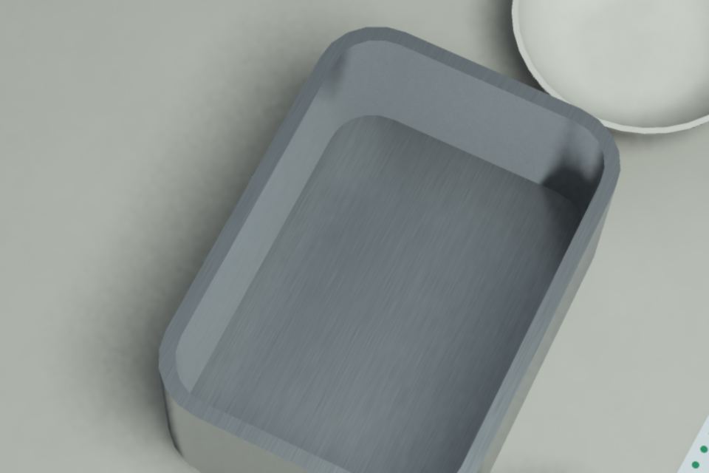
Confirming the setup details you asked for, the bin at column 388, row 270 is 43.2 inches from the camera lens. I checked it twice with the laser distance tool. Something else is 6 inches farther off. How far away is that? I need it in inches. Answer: 49.2 inches
